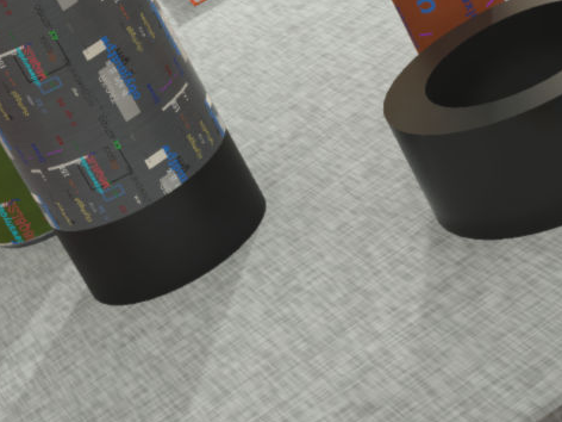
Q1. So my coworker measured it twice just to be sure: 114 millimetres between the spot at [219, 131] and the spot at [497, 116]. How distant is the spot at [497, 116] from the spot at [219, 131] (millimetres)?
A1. 114

